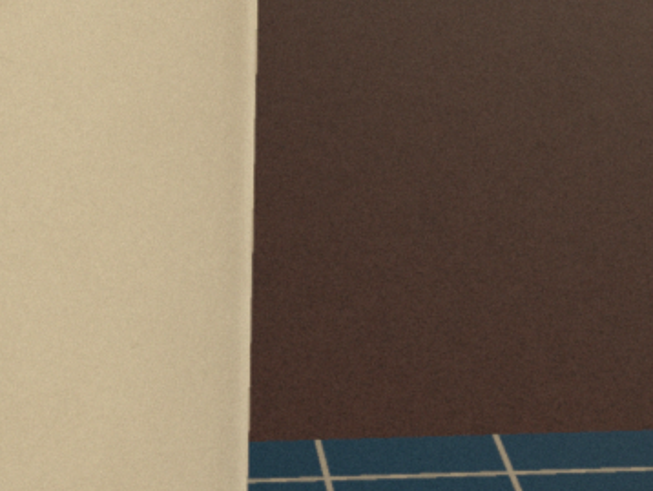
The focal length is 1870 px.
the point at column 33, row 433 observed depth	149 millimetres
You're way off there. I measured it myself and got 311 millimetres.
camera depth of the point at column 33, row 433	311 millimetres
